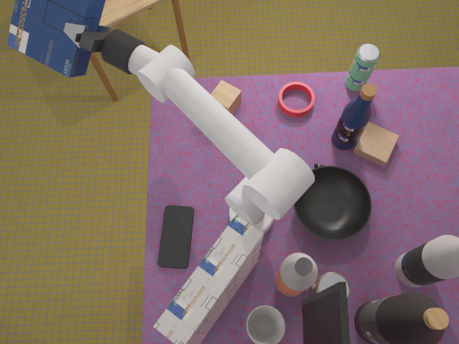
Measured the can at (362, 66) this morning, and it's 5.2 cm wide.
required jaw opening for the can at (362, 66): 5.2 cm
